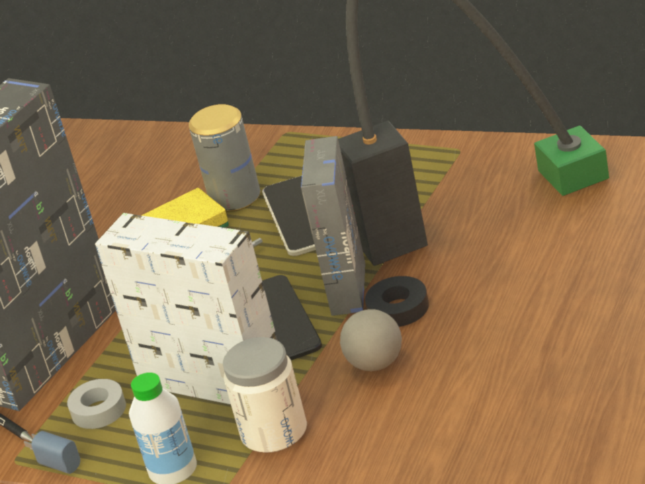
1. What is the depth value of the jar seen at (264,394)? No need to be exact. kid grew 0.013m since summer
1.9m.
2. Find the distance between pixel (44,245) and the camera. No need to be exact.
2.1m.
